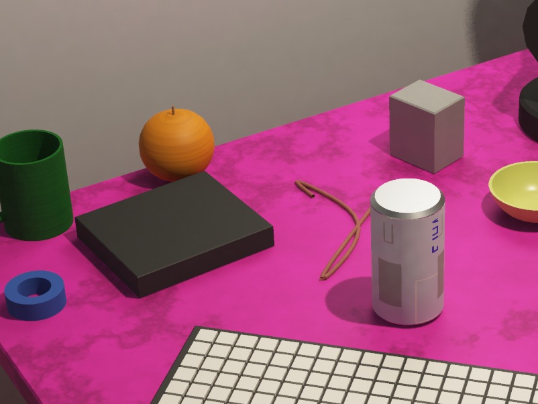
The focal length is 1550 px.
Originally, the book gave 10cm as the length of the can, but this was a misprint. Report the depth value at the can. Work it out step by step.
Actual span ≈ 13.3 cm
Edge pixels: (407, 178), (407, 325)
Span in the image = 325 − 178 = 147 px
Depth = focal length × actual span / span in the image = 1550 × 13.3 / 147 = 140.2 cm
